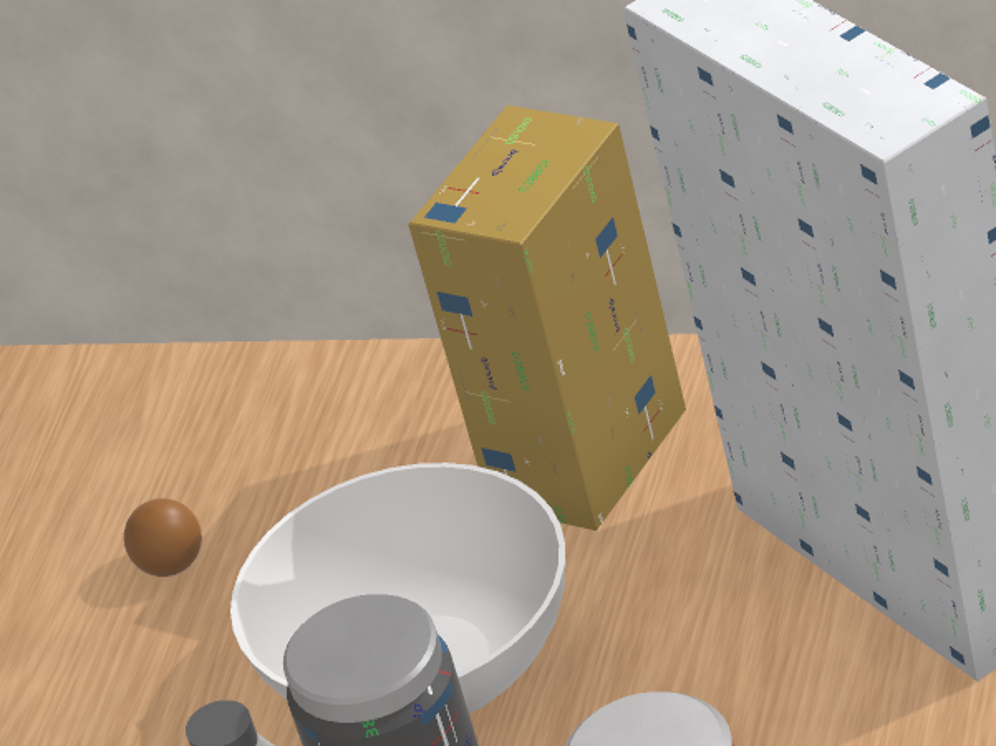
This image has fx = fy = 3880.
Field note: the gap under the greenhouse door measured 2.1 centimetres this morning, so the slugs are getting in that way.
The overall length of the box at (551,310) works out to 21 centimetres.
